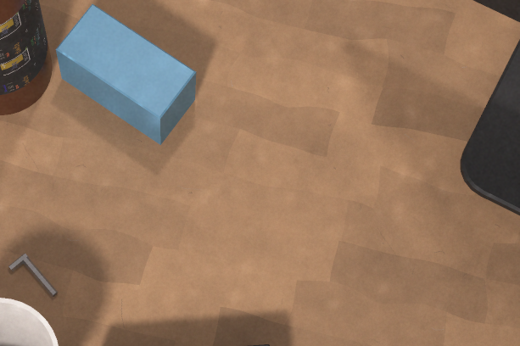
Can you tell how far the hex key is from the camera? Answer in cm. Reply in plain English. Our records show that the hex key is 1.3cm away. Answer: That 1.3cm doesn't fit this picture. I'd estimate 95.3cm.
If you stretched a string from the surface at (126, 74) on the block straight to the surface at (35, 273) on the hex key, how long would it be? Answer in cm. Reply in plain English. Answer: Around 15.7cm, point to point.
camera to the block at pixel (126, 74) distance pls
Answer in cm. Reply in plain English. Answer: Roughly 94.3cm from the viewpoint.
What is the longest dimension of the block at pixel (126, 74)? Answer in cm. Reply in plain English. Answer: I'd put the block at pixel (126, 74) at 10.2cm.
